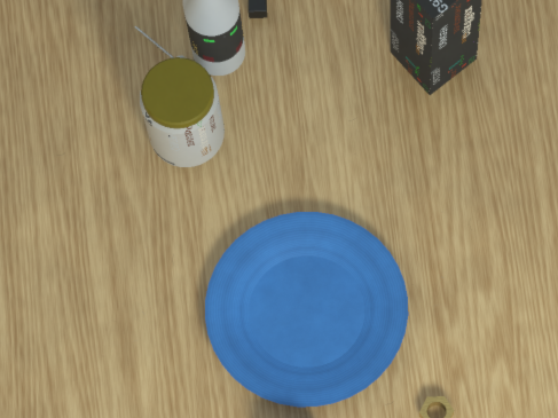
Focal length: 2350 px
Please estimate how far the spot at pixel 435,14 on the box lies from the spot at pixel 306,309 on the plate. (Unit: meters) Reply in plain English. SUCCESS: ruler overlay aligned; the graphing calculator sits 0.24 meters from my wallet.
0.36 meters
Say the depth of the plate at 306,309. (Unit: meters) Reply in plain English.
Looks like 2.56 meters.
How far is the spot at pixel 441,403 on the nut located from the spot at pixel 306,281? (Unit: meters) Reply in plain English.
I get 0.2 meters.
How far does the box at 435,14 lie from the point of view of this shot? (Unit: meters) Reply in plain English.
The camera is 2.44 meters from the box at 435,14.
